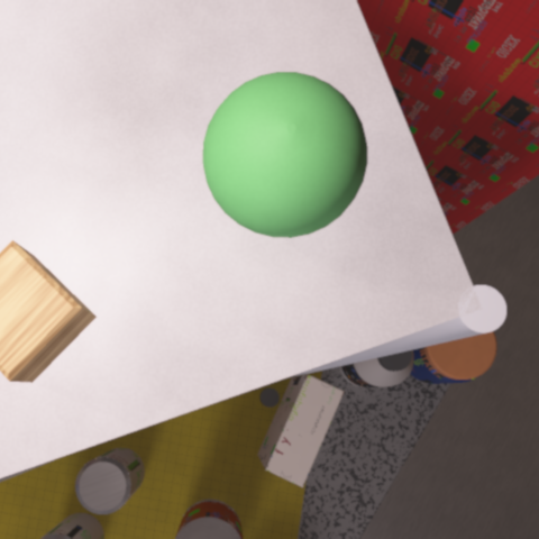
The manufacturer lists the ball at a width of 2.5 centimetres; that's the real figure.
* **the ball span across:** 2.5 centimetres
